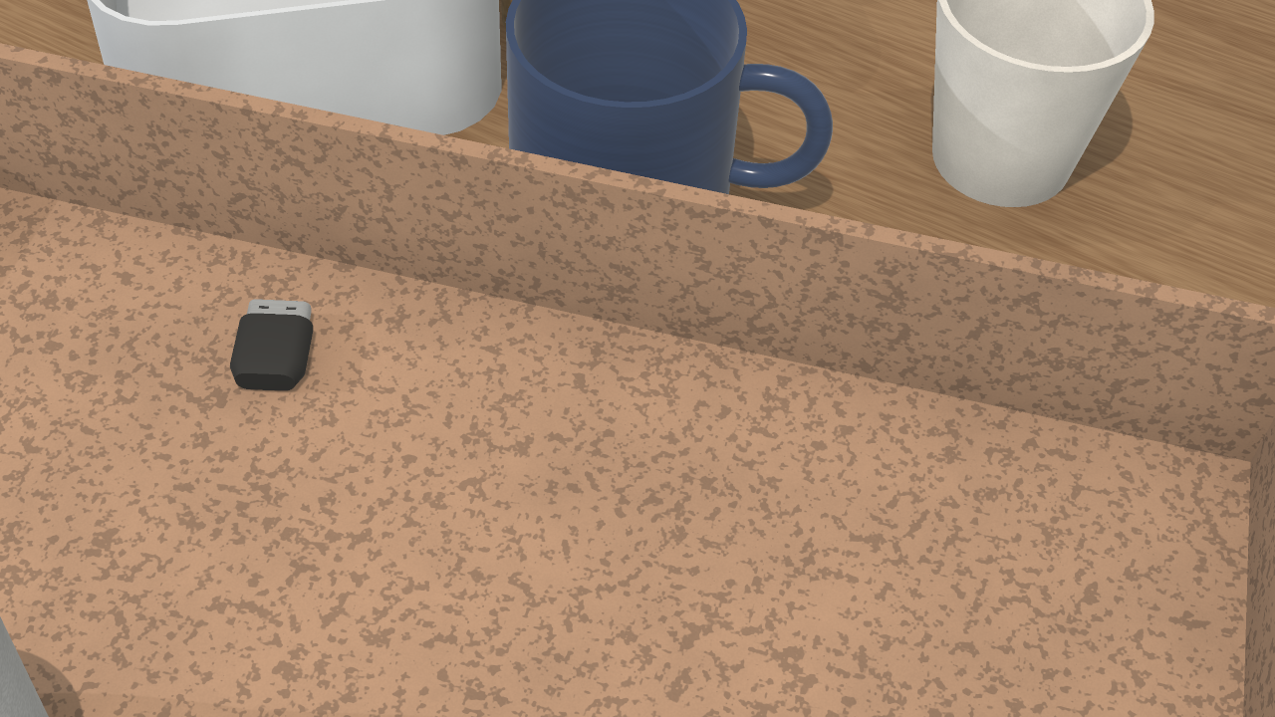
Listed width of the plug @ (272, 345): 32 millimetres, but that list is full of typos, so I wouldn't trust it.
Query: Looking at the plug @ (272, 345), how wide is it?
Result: 26 millimetres.
